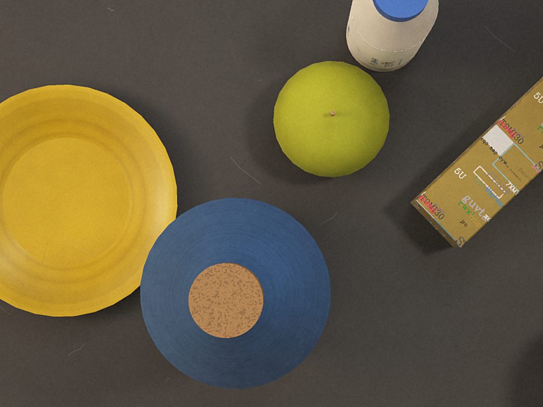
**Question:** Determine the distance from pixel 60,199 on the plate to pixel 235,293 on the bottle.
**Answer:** 335 millimetres

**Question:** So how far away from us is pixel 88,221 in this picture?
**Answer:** 841 millimetres

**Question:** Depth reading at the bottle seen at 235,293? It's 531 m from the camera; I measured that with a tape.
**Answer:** That 531 m doesn't fit this picture. I'd estimate 531 millimetres.

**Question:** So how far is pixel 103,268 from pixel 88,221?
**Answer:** 32 millimetres

